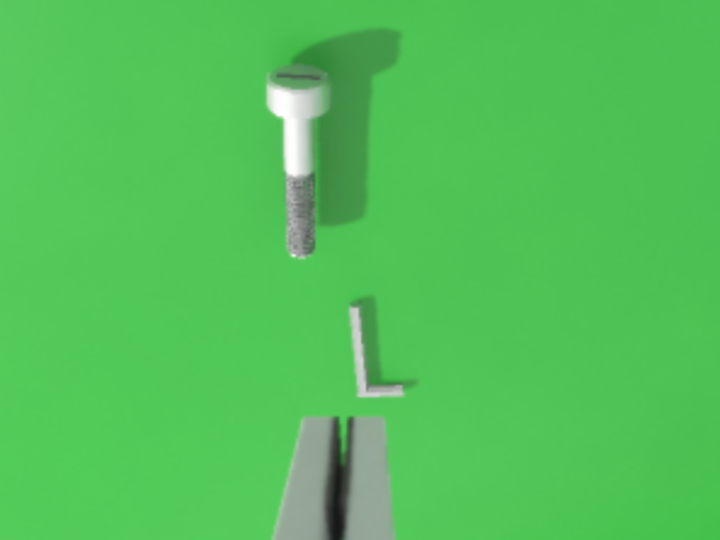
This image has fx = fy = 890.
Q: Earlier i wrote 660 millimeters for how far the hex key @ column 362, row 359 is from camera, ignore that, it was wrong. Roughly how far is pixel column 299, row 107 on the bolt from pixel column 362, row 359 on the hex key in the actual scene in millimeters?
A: 92
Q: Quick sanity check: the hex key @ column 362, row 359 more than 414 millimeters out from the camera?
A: no
